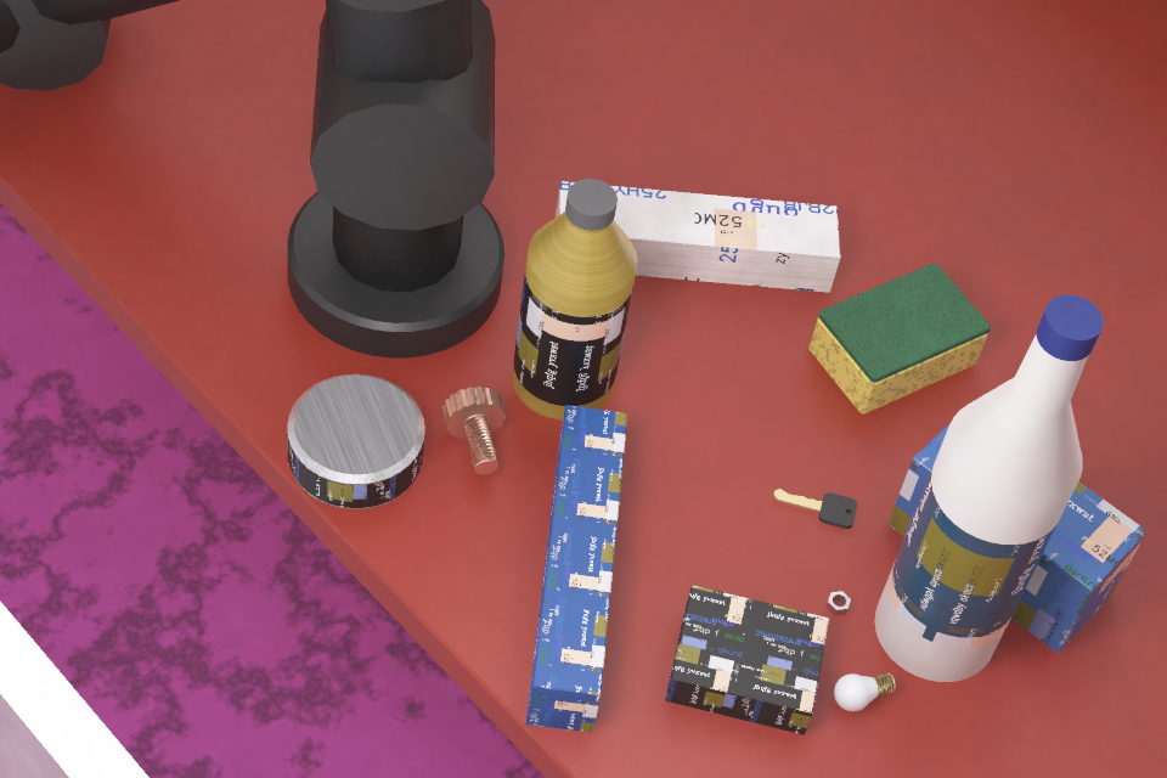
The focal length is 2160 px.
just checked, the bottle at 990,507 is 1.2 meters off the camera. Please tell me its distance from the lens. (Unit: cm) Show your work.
Depth = 120.0 cm, as given
There's nothing to calculate: the depth is 120.0 cm.
